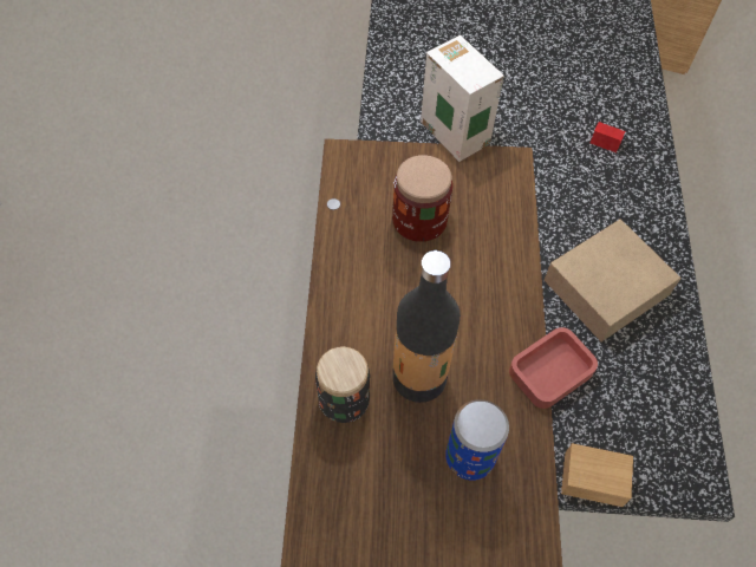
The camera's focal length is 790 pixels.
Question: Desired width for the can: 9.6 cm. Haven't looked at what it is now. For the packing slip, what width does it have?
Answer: 6.2 cm

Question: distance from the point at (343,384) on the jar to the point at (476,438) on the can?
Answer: 17.9 cm

